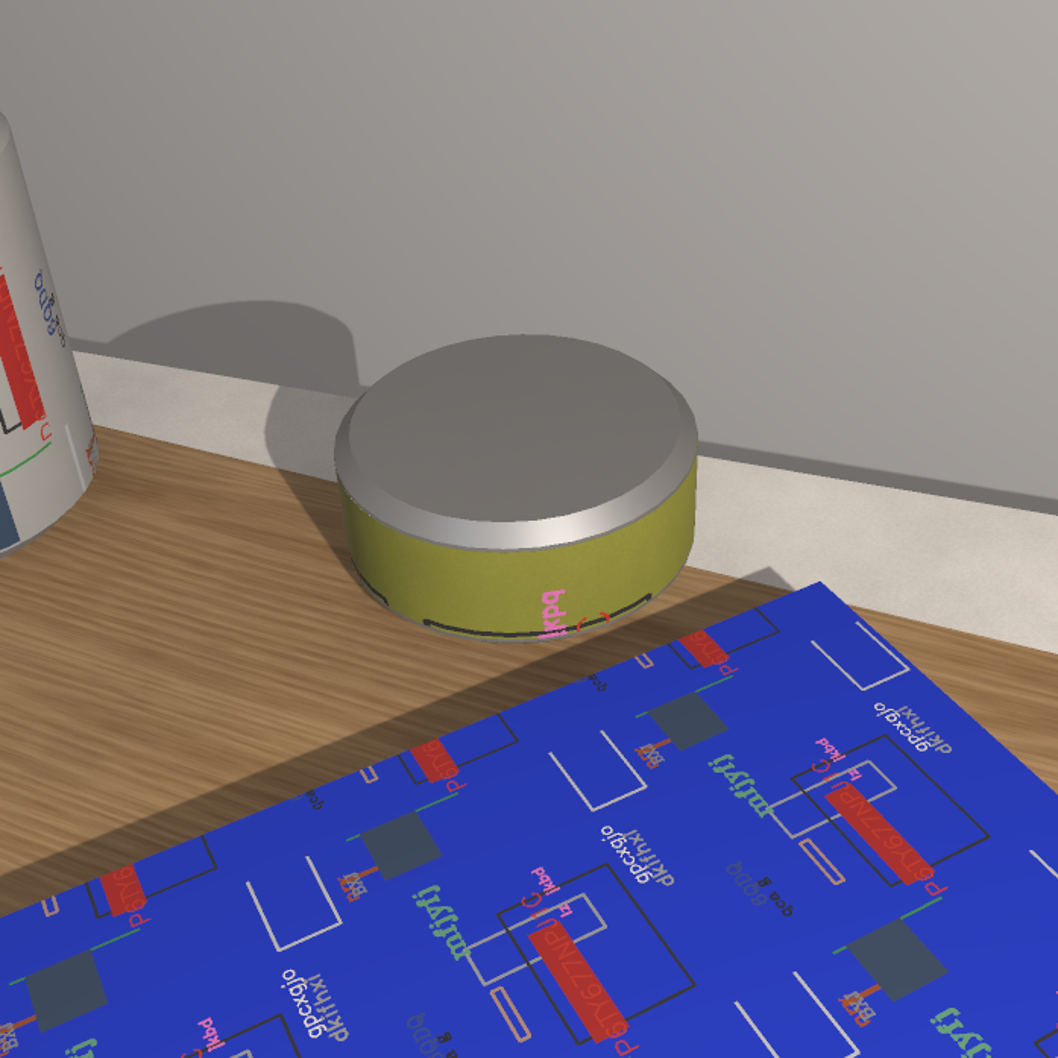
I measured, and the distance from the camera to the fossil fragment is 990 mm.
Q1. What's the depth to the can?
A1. 308 mm

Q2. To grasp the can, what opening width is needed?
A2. 80 mm

